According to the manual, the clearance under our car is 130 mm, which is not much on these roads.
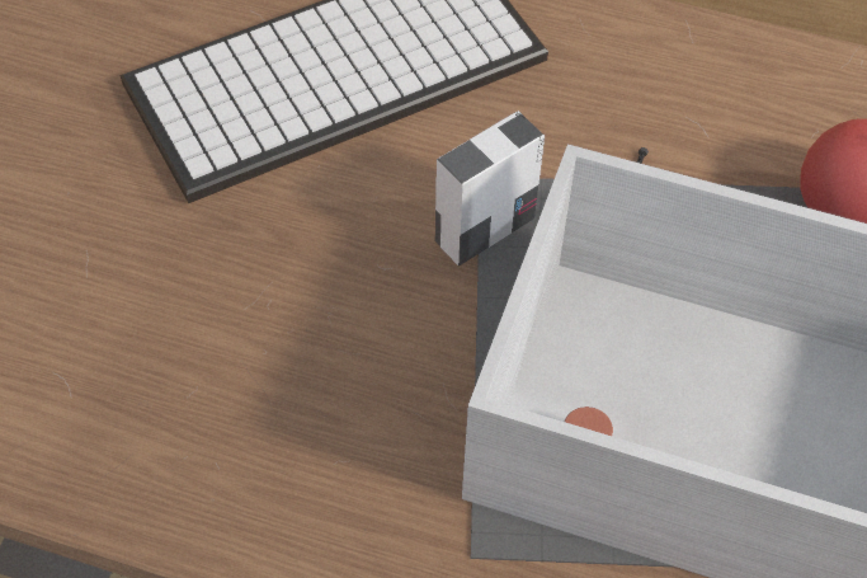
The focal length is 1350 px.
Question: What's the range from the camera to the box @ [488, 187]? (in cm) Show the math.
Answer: True span ≈ 8.4 cm
Edge pixels: (435, 220), (541, 153)
Span in pixels = sqrt((541 - 435)^2 + (220 - 153)^2) = 125 px
Depth = focal length * true span / span in pixels = 1350 * 8.4 / 125 = 90.7 cm
